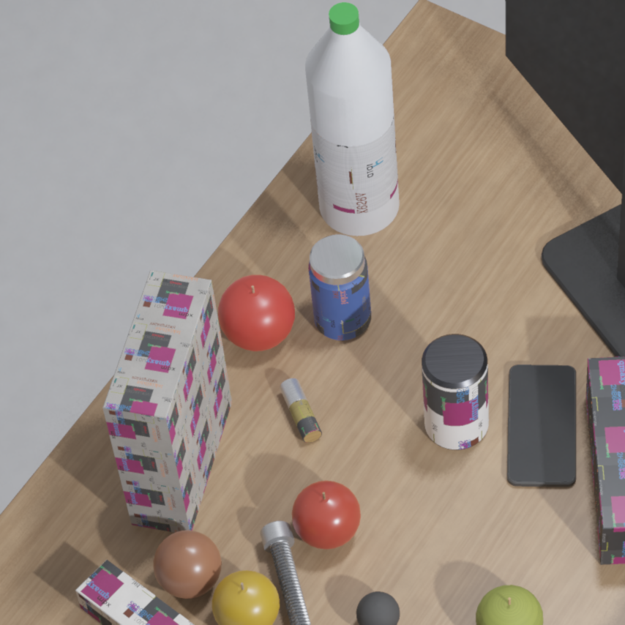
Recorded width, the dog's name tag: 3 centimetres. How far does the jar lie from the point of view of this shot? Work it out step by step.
Physical span: about 5.9 cm
Edge pixels: (311, 290), (368, 284)
Span in the image = sqrt((368 - 311)^2 + (290 - 284)^2) = 57 px
Focal length: about 2480 px
Depth = focal length * physical span / span in the image = 2480 * 5.9 / 57 = 256.7 cm
